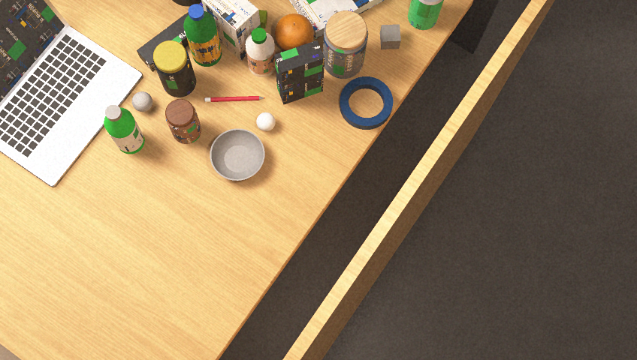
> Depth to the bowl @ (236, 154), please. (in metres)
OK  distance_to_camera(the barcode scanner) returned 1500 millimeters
around 1.72 meters
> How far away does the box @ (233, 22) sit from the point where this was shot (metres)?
around 1.64 meters
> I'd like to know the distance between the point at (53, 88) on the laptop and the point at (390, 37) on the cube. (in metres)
around 0.72 meters
